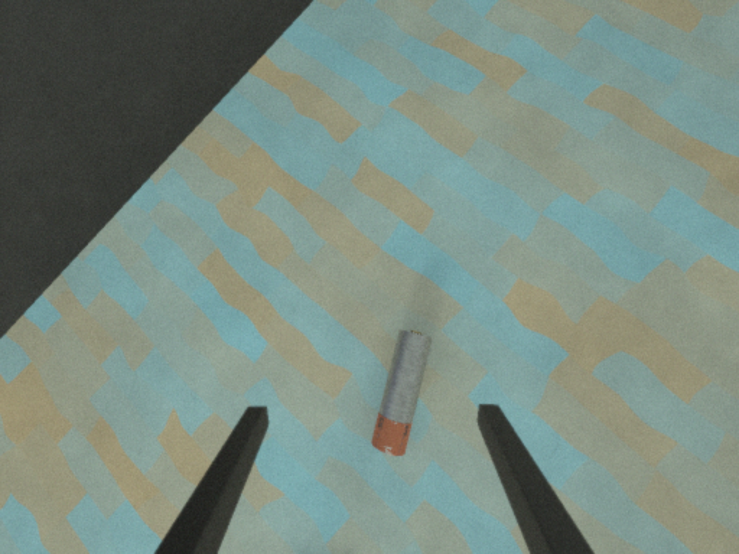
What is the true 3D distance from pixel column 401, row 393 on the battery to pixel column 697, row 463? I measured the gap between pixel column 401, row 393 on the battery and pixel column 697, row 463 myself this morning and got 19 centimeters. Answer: 19 centimeters
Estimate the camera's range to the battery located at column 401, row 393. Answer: About 21 centimeters
